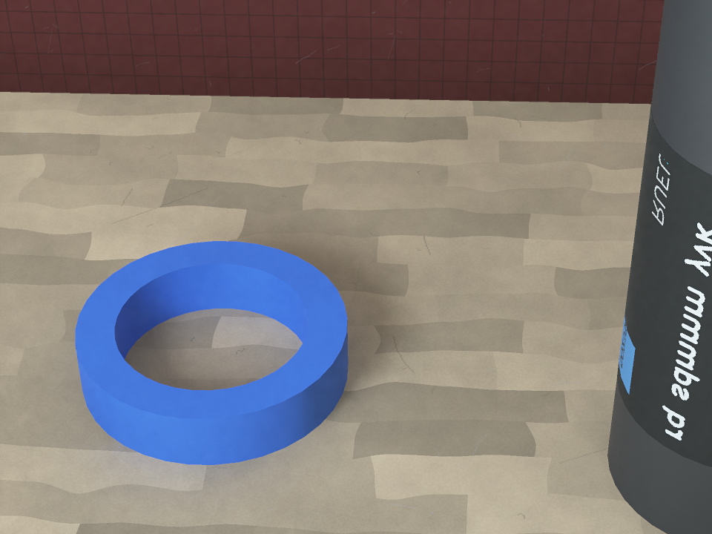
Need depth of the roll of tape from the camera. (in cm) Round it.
59
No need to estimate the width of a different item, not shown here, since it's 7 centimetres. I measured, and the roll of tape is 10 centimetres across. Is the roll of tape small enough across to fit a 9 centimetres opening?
Nope.
